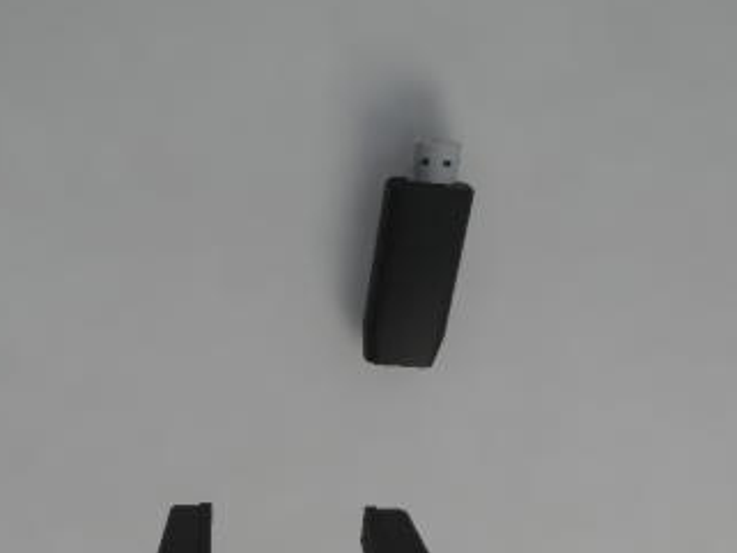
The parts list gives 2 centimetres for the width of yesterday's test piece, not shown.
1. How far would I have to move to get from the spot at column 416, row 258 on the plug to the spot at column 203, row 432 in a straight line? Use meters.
0.054
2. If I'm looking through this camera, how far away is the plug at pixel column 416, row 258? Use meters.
0.152
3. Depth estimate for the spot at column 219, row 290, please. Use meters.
0.156
